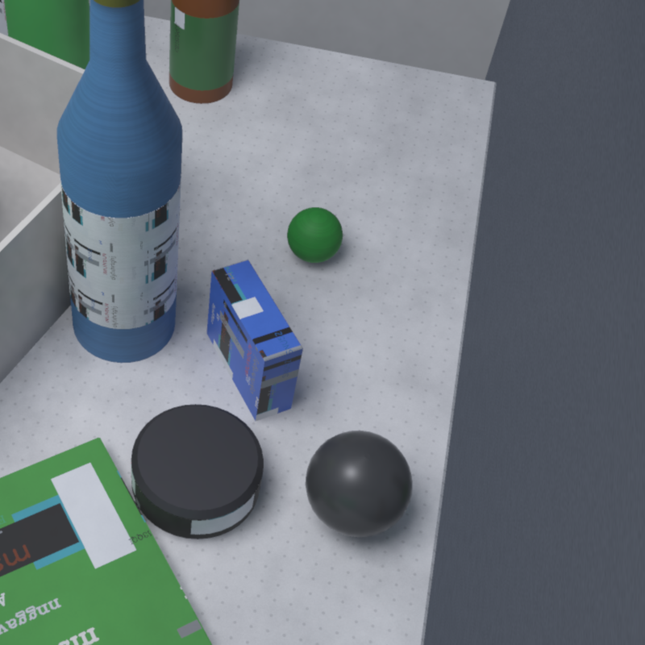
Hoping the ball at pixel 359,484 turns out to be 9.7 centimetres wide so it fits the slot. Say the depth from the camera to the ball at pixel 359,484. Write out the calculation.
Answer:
Real size ≈ 6.4 cm
Edge pixels: (305, 483), (411, 483)
Size in pixels = 411 - 305 = 106 px
Focal length ≈ 1060 px
Distance = focal length × real size / size in pixels = 1060 × 6.4 / 106 = 64.0 cm
